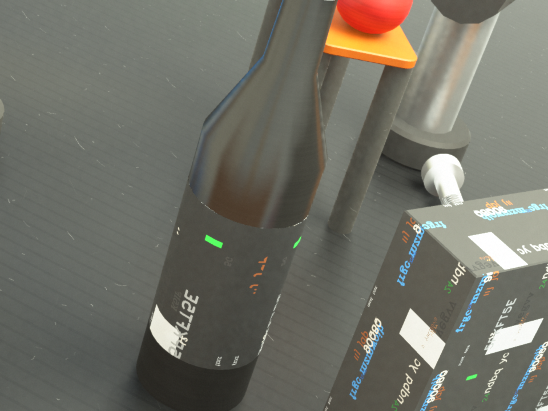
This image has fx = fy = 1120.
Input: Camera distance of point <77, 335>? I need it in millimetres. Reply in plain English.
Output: 754 millimeters from the camera.
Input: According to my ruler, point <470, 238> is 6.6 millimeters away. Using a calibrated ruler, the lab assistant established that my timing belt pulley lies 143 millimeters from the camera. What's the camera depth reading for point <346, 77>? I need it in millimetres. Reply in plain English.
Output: Depth: 1227 millimeters.
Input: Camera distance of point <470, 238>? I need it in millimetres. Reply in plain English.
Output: About 615 millimeters, going by the photo. Is 6.6 millimeters a typo?
